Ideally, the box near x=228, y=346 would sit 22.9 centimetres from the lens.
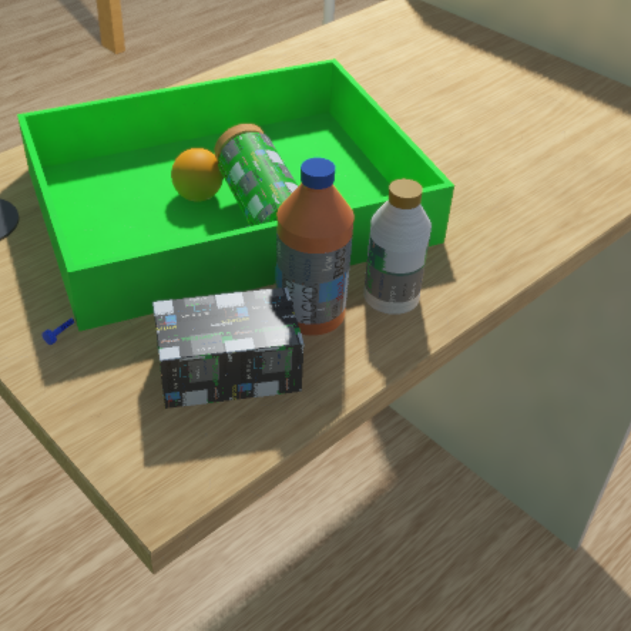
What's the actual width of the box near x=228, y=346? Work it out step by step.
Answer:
Distance ≈ 75.0 cm
Edge pixels: (158, 355), (303, 339)
Size in the image = √((303 − 158)² + (355 − 339)²) = 146 px
Focal length ≈ 880 px
True size = distance × size in the image / focal length = 75.0 × 146 / 880 = 12.4 cm
